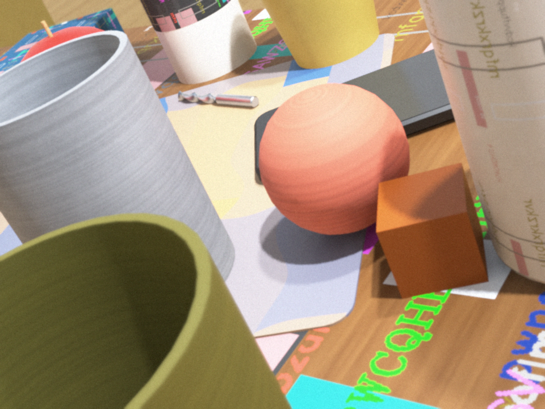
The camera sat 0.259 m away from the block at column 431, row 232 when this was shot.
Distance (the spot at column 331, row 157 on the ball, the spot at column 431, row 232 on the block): 0.047 m
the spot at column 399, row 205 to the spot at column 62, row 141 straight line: 0.117 m
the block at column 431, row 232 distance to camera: 0.259 m
